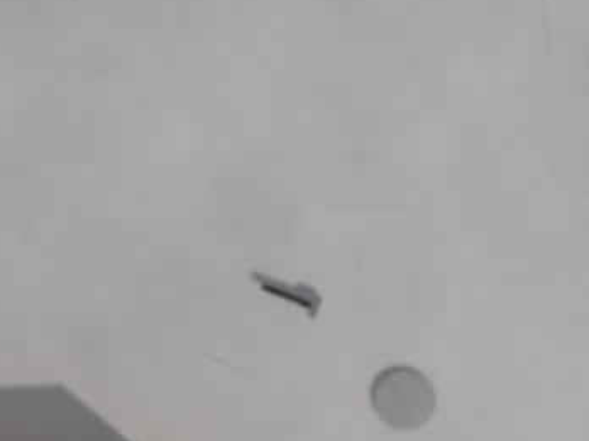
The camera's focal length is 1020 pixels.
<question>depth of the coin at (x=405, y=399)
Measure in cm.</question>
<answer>33.5</answer>
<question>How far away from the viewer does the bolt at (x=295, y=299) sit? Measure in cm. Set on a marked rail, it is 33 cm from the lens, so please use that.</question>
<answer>33</answer>
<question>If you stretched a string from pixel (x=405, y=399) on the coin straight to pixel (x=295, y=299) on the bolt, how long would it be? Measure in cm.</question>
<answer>4.7</answer>
